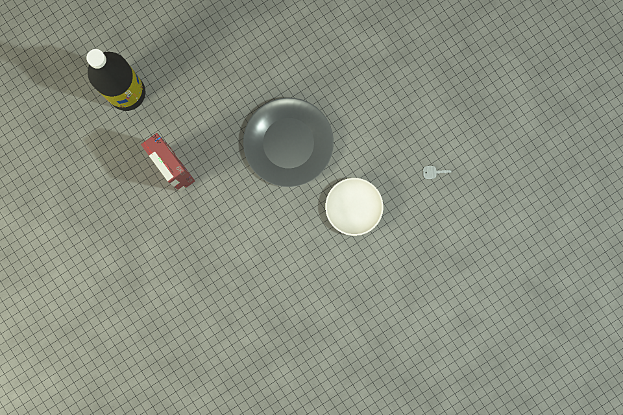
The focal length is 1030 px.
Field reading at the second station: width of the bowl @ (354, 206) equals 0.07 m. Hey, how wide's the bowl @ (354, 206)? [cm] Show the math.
Actual size = 7.0 cm (as stated)
There's nothing to calculate: the width is 7.0 cm.
